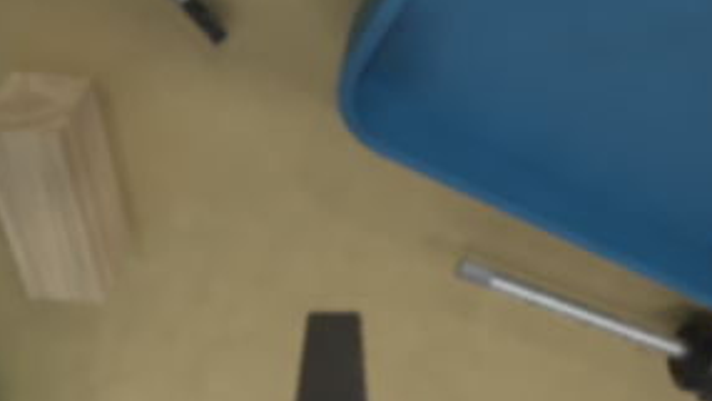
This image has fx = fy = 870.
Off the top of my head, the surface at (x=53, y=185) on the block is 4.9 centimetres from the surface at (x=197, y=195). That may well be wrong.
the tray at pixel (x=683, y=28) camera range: 19.7 centimetres
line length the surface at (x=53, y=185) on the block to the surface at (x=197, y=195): 4.3 centimetres
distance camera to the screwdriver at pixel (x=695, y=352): 25.5 centimetres
